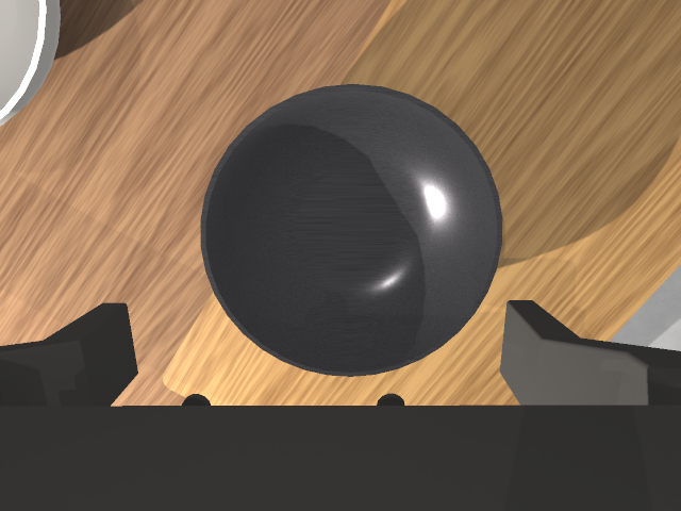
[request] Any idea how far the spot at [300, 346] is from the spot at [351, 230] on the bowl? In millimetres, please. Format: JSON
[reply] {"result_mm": 82}
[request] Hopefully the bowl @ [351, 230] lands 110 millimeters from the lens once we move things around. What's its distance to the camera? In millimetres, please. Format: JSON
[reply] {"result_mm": 288}
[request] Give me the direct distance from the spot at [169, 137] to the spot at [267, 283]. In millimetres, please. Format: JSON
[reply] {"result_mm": 111}
